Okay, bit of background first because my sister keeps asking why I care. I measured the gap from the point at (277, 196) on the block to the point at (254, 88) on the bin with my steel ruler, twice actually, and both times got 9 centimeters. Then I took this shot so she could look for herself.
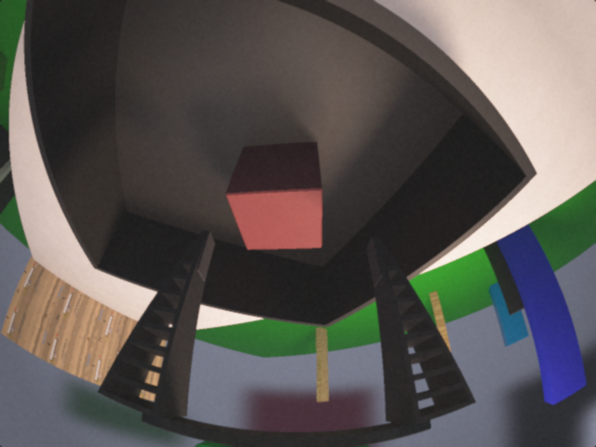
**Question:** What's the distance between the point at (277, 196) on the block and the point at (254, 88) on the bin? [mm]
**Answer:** 90 mm

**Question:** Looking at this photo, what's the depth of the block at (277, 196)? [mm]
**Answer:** 155 mm

